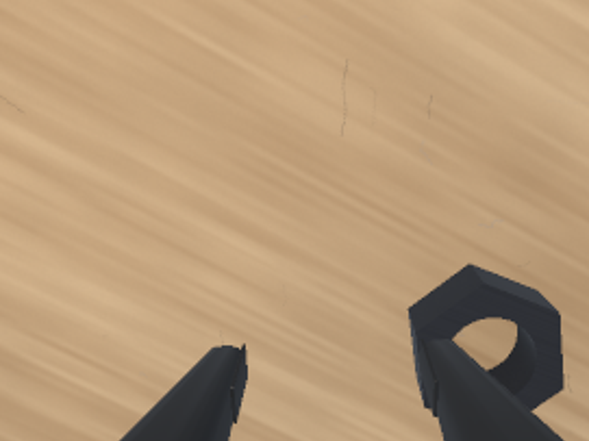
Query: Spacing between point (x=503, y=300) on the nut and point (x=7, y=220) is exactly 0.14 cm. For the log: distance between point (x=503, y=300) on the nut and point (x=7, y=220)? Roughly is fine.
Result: I think there's been a mix-up: it looks like 0.14 m, not 0.14 cm.
